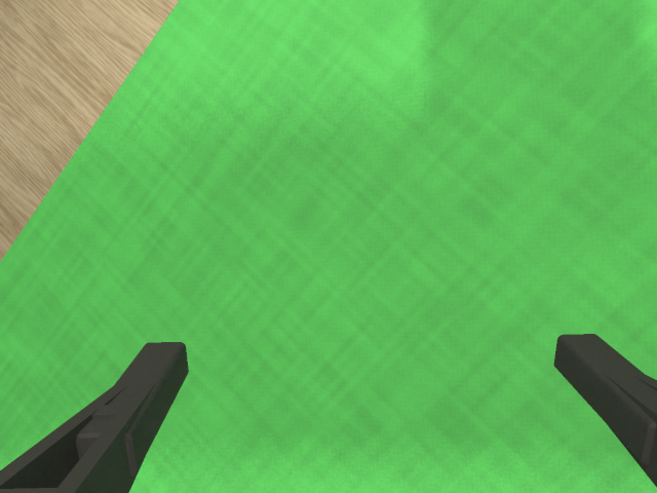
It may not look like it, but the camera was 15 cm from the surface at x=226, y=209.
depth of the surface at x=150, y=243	15.8 cm
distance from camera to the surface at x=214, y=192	15.1 cm
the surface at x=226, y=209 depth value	15 cm
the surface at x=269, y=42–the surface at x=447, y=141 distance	6.4 cm
